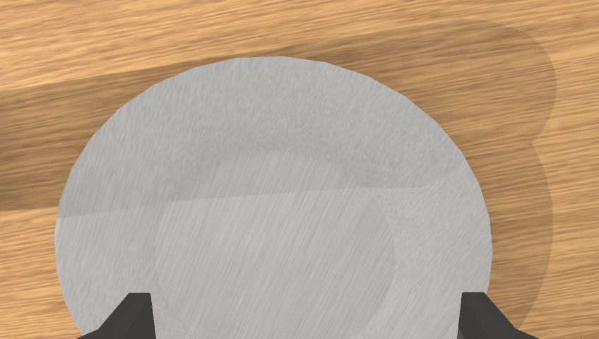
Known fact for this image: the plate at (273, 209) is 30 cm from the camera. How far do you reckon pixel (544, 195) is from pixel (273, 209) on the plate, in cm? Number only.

17.7

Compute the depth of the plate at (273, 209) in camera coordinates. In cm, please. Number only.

30

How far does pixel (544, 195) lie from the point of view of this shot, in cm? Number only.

30.2

